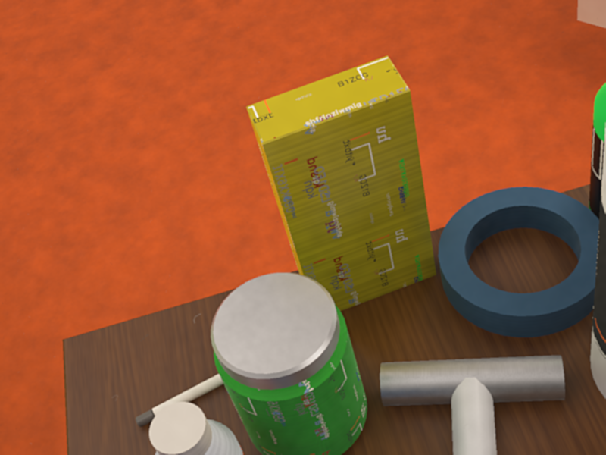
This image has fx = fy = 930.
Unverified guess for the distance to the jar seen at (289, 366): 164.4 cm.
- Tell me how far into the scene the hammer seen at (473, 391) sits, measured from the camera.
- I'd estimate 55.7 cm.
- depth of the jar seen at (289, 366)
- Close to 49.7 cm.
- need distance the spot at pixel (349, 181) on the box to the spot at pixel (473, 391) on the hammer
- My estimate is 14.6 cm.
